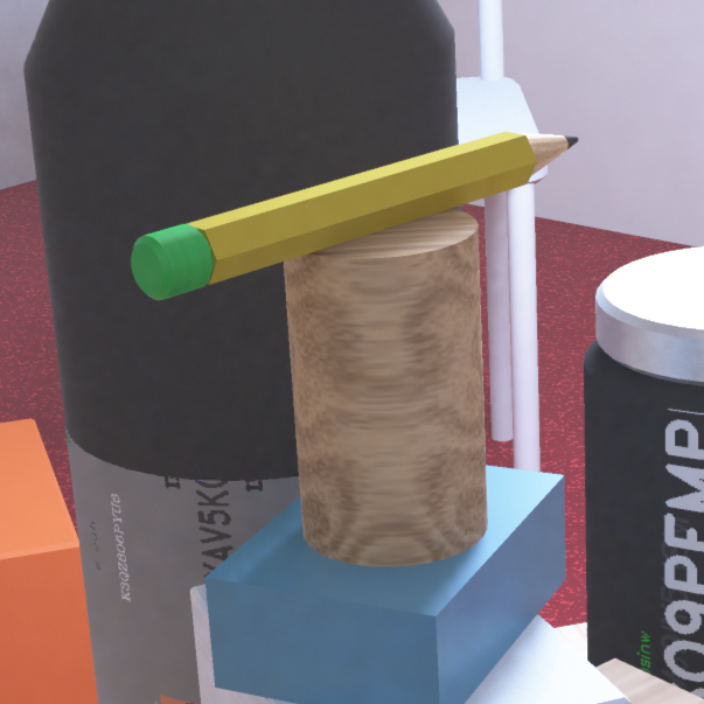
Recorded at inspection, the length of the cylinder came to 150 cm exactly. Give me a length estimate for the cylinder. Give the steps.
150 cm can't be right, so I'll go by the picture.
Distance from the camera ≈ 32.2 cm
Opposite edges: (380, 232), (403, 565)
Size in pixels = sqrt((403 - 380)^2 + (565 - 232)^2) = 334 px
Focal length ≈ 1970 px
Physical size = distance from the camera * size in pixels / focal length = 32.2 * 334 / 1970 = 5.5 cm
